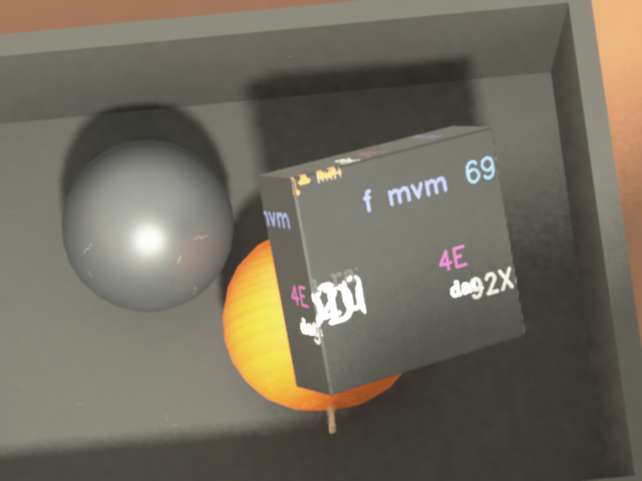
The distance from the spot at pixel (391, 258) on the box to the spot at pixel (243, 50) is 12.2 centimeters.
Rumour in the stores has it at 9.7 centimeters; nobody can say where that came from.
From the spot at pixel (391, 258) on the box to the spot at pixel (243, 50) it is 12.2 centimeters.
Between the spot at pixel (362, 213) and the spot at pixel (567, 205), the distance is 14.7 centimeters.
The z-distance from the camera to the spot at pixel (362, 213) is 73.1 centimeters.
